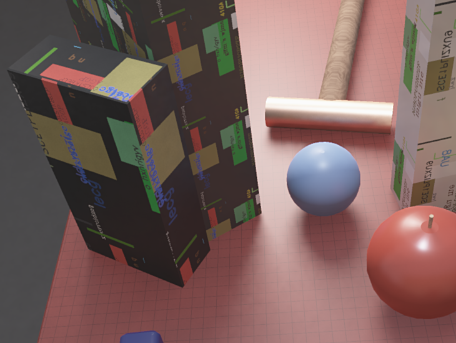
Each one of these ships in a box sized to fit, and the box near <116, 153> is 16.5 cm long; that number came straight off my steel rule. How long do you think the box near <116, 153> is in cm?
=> 16.5 cm
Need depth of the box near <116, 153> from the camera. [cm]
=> 35.1 cm
